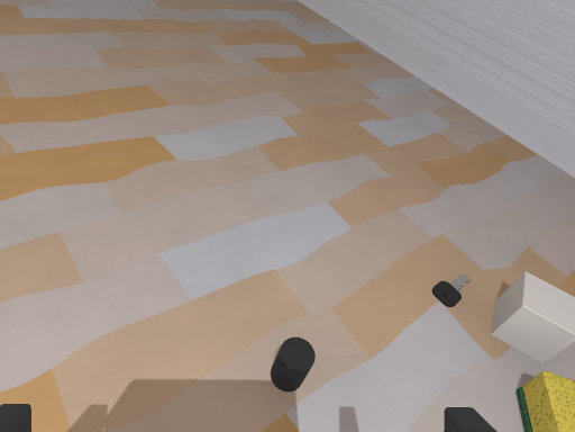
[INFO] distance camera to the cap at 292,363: 21 cm.
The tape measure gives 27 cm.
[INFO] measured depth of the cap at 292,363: 27 cm.
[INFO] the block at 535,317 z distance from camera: 34 cm.
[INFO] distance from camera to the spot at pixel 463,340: 36 cm.
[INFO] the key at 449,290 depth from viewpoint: 40 cm.
